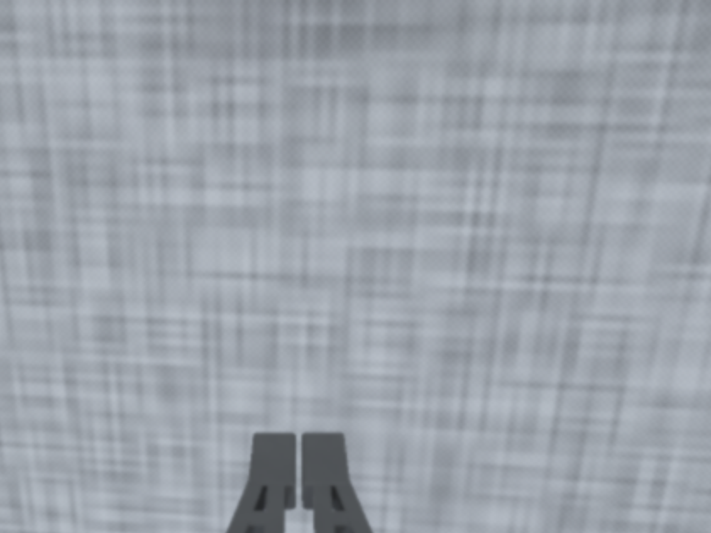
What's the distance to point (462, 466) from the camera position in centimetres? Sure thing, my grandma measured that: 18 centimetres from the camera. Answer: That's given as 18 centimetres.
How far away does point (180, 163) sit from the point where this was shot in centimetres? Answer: It's 16.1 centimetres away.
